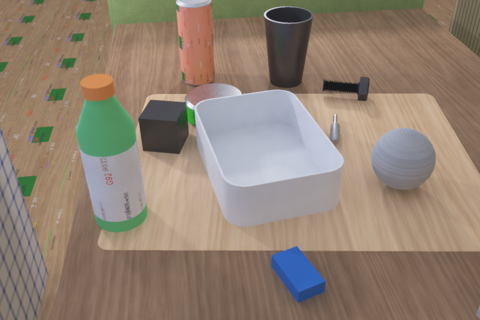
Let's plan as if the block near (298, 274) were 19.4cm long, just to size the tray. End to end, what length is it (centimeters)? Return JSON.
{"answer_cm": 5.3}

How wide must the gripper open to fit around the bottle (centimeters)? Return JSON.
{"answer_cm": 5.5}

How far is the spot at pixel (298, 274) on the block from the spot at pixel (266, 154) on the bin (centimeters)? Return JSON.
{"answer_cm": 21.6}

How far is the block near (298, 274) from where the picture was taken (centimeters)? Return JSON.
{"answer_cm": 48.9}

